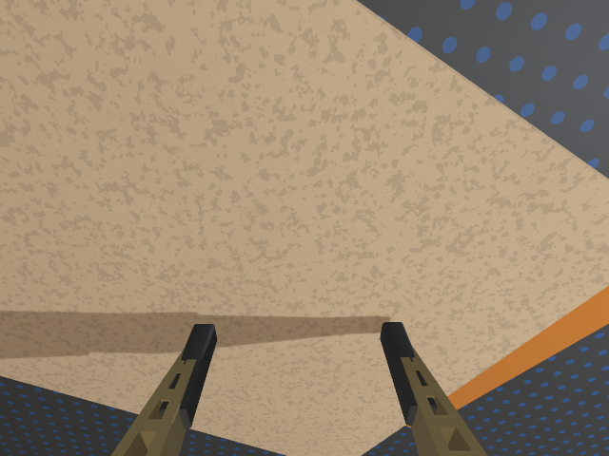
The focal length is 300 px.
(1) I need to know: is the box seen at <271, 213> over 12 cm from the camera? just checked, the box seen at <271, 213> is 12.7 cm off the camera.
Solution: yep
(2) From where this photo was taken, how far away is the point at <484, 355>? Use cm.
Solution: The camera sees the point at <484, 355> at a depth of 17.1 cm.
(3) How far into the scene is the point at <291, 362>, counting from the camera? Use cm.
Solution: In camera coordinates, the point at <291, 362> has a depth of 17.9 cm.
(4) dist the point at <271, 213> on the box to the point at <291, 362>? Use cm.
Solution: Measured in 3D, the distance from the point at <271, 213> on the box to the point at <291, 362> is 10.1 cm.
